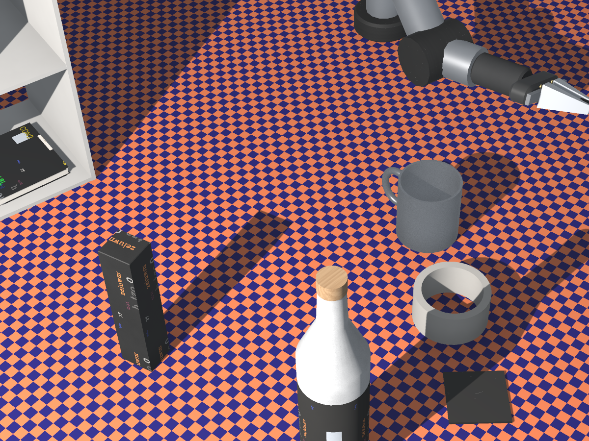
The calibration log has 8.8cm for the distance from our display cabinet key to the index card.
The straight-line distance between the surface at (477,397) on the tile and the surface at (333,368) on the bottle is 28.2cm.
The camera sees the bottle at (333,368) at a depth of 107.7cm.
